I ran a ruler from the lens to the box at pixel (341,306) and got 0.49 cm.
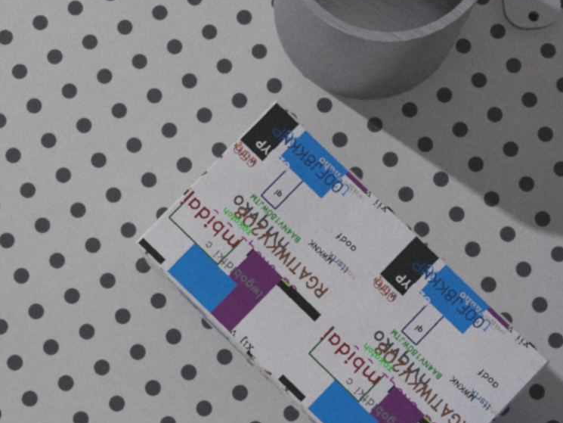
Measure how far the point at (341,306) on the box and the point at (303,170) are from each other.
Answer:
0.044 m
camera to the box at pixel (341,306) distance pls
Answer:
About 0.49 m, going by the photo. Is 0.49 cm a typo?
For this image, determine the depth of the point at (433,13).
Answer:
0.577 m
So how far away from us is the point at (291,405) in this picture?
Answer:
0.562 m
